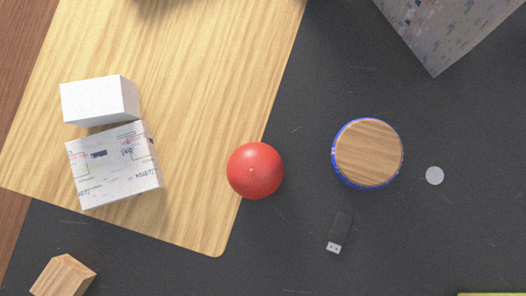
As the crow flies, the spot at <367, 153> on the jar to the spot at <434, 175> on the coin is 13.2 cm.
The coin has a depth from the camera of 71.9 cm.
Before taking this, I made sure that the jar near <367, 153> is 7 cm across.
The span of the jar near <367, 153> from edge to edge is 7 cm.
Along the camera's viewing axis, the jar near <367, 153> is 64.9 cm out.
